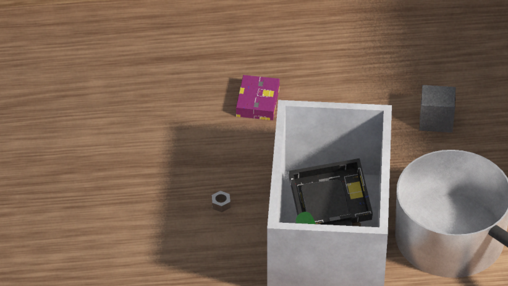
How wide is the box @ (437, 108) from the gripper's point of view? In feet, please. Something like 0.2 ft.
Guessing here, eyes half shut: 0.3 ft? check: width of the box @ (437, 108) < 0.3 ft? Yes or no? yes
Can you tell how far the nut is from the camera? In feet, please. The camera is 11.3 ft from the nut.
